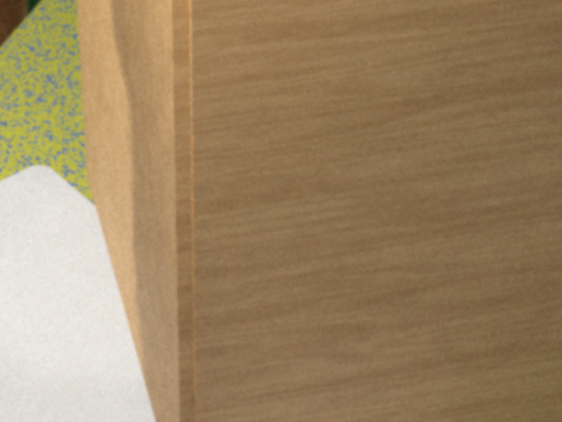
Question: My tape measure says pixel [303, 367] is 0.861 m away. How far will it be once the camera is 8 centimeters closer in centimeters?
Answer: 78.1

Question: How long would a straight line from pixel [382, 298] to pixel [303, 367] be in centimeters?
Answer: 5.3

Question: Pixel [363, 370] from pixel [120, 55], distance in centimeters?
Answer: 19.6

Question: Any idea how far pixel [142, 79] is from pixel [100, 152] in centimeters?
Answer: 21

